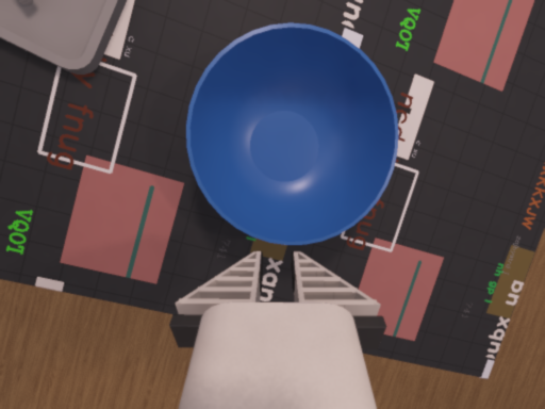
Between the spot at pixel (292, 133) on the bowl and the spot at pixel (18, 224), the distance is 28.1 cm.
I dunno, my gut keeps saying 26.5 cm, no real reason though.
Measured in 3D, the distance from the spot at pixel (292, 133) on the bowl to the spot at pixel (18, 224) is 28.1 cm.
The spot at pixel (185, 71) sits 26 cm from the camera.
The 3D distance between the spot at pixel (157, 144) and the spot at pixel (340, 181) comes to 18.8 cm.
